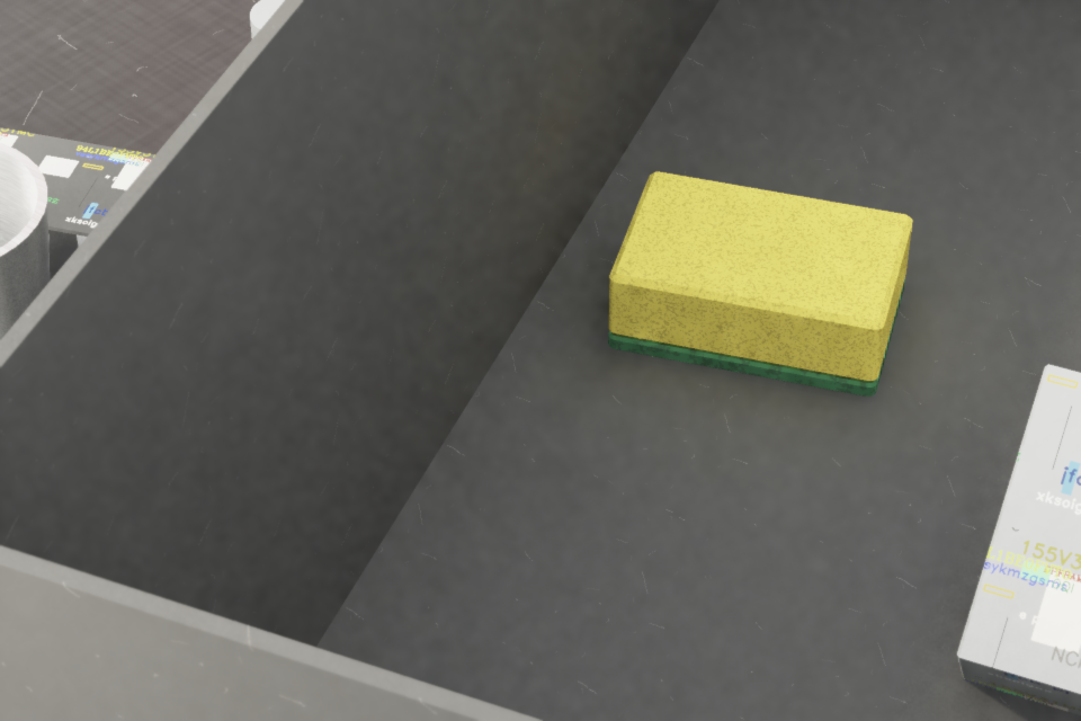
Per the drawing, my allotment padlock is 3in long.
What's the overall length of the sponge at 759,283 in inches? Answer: 3.7in
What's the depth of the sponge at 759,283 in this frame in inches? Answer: 32.9in
